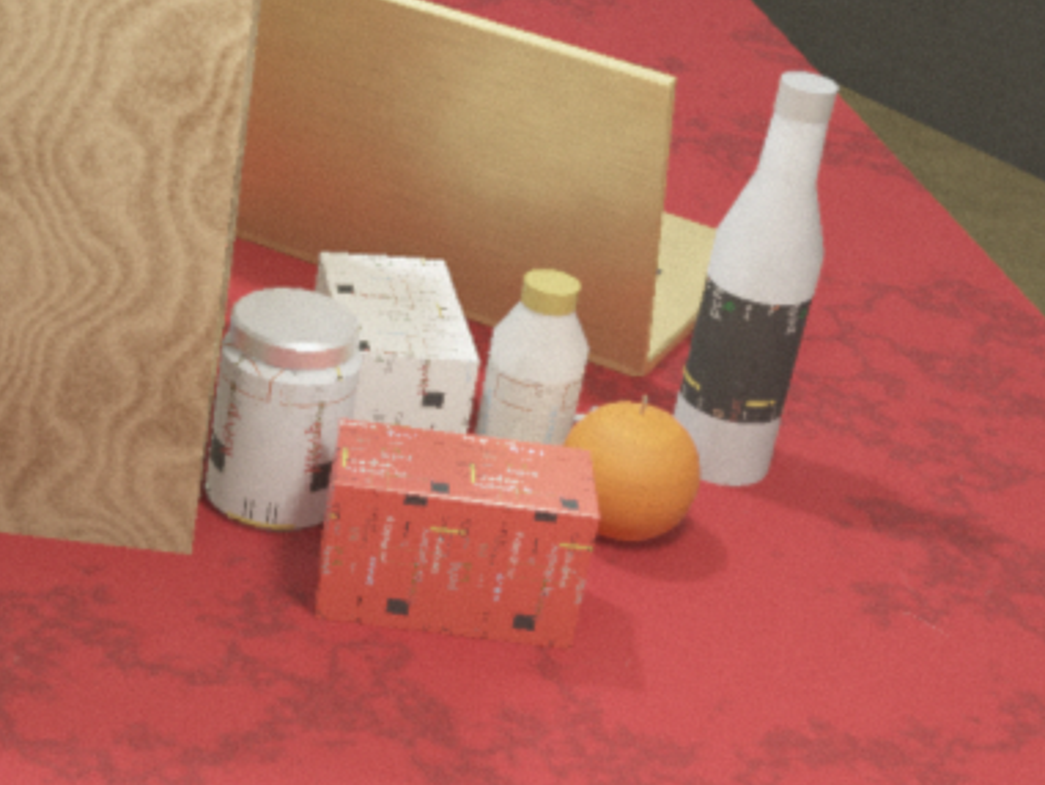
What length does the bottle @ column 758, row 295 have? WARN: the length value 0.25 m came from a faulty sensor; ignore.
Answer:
Approximately 0.24 m
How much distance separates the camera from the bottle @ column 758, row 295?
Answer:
Approximately 1.21 m
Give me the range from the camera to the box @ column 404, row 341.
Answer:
Approximately 1.22 m
